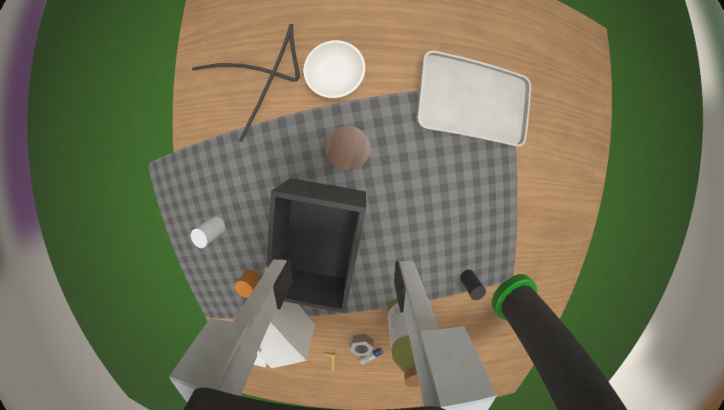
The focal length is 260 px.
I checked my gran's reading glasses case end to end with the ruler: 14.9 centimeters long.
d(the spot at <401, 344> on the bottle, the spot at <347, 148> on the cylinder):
25.7 centimeters
